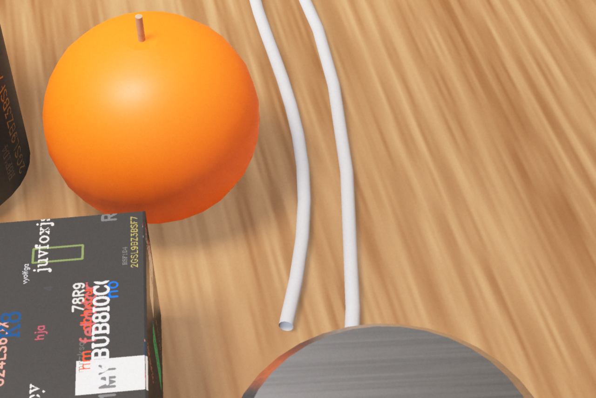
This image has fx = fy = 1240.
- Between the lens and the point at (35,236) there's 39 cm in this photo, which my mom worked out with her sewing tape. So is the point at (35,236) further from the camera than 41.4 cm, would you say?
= no
